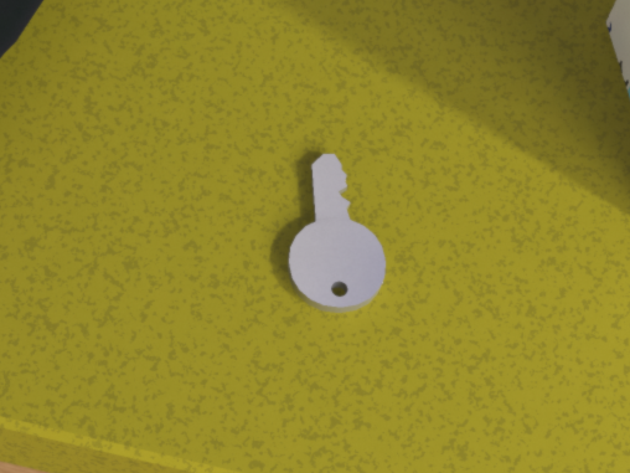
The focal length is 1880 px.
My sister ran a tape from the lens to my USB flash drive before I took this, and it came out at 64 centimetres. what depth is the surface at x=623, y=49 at The camera is 48.8 centimetres from the surface at x=623, y=49.
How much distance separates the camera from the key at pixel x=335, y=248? About 45.8 centimetres.
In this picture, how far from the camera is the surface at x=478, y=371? The surface at x=478, y=371 sits about 45.2 centimetres away.
